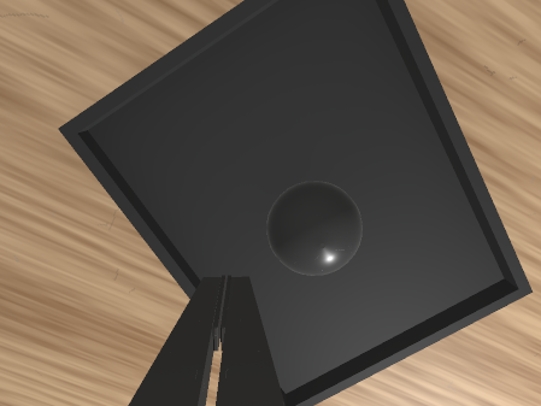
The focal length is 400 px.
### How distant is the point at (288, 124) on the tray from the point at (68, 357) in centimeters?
17.7 cm or so.

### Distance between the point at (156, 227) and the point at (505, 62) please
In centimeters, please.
18.2 cm or so.

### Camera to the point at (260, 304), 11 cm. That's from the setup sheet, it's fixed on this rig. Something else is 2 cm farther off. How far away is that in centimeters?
Going by the figure you gave, it's 13 cm.

